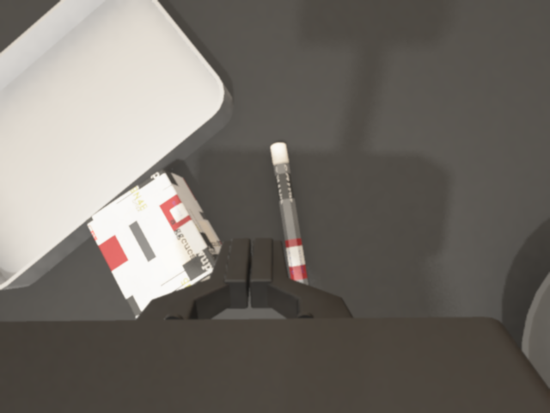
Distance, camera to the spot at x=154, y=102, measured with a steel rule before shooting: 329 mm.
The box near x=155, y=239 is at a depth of 276 mm.
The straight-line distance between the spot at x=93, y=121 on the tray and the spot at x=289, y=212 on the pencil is 192 mm.
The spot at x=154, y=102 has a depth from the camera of 329 mm.
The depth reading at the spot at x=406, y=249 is 289 mm.
